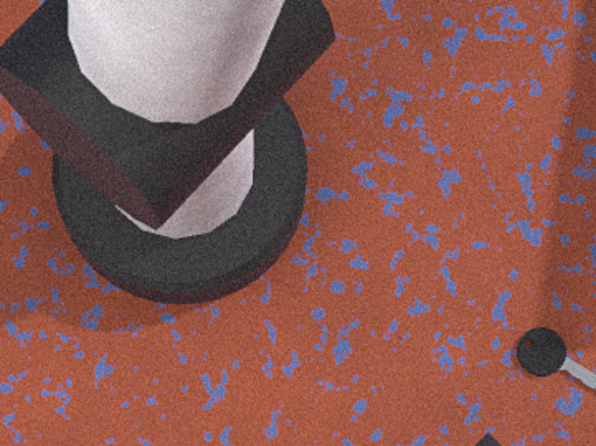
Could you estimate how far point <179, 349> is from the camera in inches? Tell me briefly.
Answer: About 33.5 inches.
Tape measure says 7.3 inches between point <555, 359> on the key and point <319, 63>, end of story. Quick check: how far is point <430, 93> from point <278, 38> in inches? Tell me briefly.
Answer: Straight line: 9.3 inches.
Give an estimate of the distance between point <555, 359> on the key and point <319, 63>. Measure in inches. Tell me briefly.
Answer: It comes to 7.3 inches.
